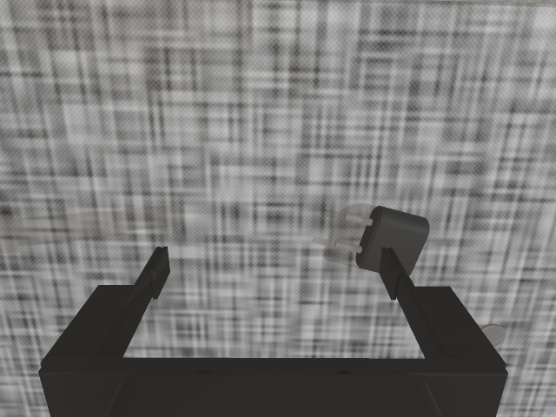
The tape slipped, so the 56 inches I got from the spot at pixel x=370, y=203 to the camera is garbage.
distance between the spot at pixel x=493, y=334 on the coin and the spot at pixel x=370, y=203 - 5 inches
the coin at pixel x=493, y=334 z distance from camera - 11 inches
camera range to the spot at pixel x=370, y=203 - 10 inches
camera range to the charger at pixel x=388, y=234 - 9 inches
